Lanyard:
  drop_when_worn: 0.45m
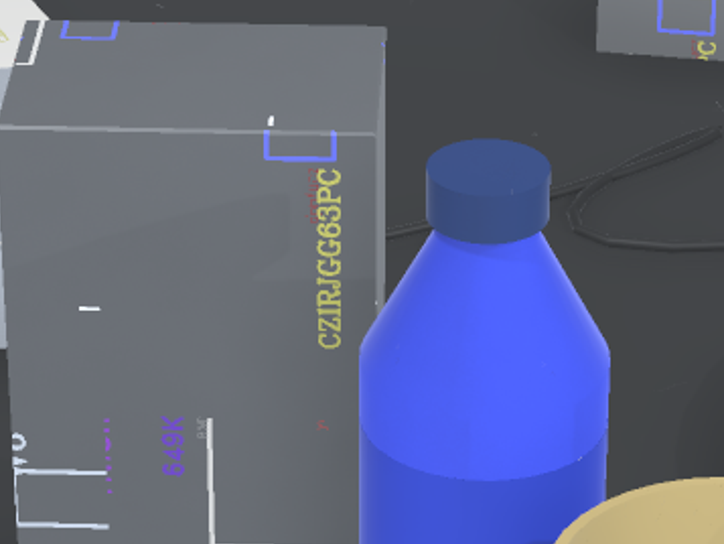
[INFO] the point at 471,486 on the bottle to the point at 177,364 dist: 0.1m
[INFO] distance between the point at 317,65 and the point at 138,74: 0.05m
